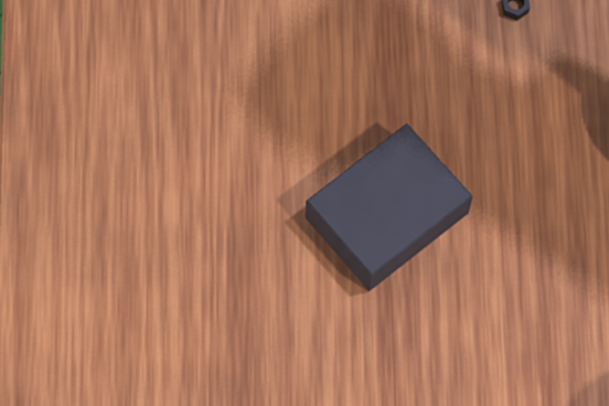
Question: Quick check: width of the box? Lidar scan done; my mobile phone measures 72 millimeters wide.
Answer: The physical width of the box comes out to 66 millimeters.

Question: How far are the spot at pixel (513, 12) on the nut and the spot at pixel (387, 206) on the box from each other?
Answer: A straight line from the spot at pixel (513, 12) on the nut to the spot at pixel (387, 206) on the box would be 129 millimeters long.

